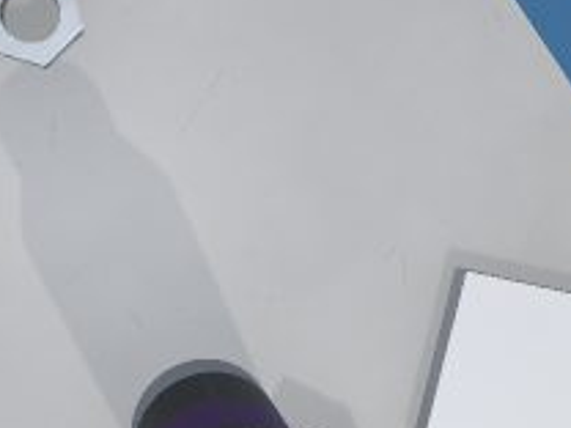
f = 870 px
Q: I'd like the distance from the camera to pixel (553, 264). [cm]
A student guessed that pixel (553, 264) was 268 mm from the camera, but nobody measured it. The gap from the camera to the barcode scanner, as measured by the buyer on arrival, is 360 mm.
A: 29.8
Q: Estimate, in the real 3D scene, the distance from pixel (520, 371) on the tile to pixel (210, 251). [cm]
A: 11.1
